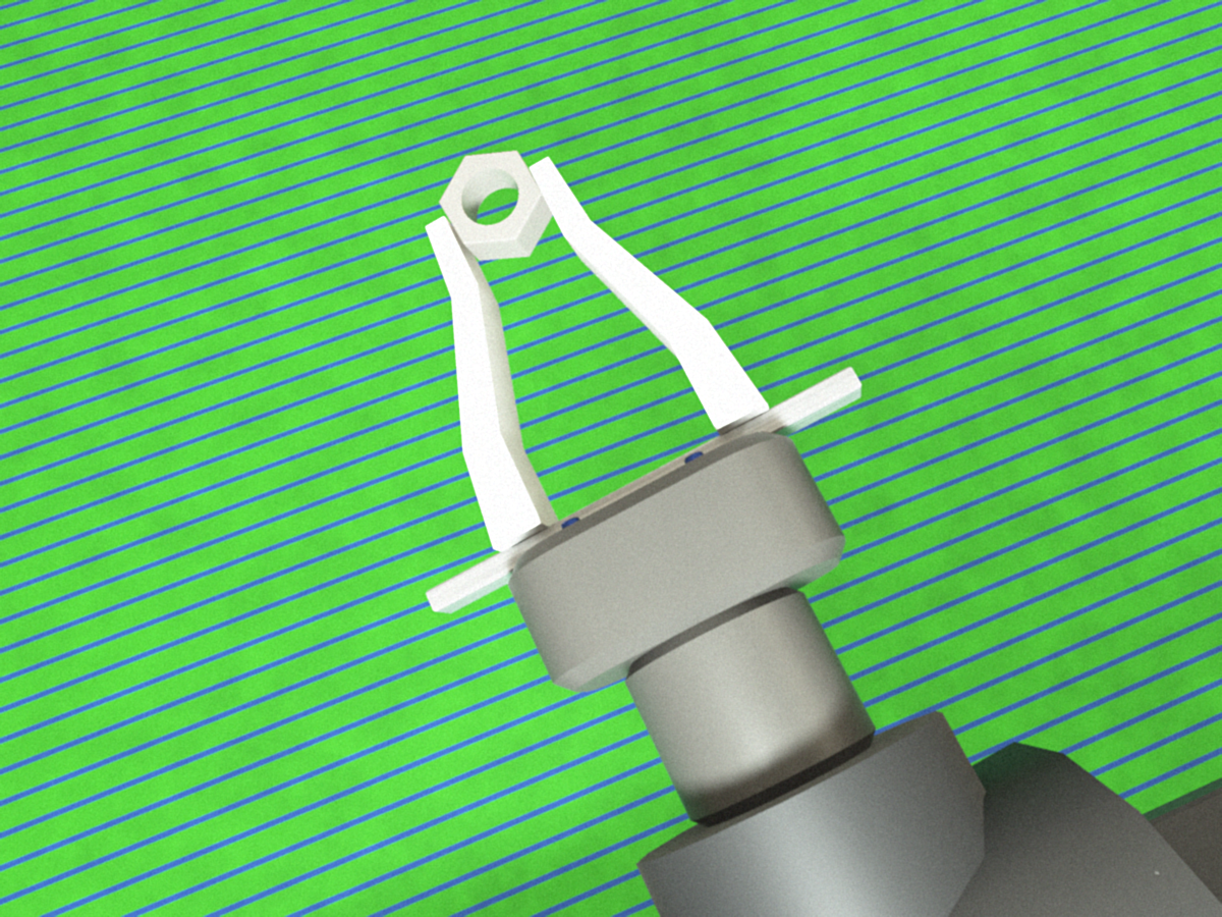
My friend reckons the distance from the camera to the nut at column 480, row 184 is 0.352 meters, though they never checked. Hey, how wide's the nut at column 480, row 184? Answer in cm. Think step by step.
Distance ≈ 31.4 cm
Endpoints: (456, 230), (535, 183)
Apparent size = √((535 - 456)² + (230 - 183)²) = 92 px
Focal length ≈ 1150 px
True size = distance × apparent size / focal length = 31.4 × 92 / 1150 = 2.5 cm
